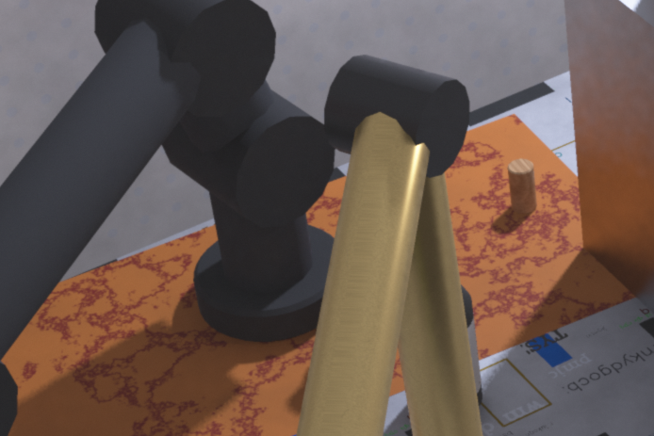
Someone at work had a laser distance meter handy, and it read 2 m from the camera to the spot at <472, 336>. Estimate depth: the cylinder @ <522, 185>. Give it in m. 2.2 m
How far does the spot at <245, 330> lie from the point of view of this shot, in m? 2.1 m
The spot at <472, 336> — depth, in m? 2 m
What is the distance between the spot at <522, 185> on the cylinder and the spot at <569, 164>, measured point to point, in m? 0.1 m
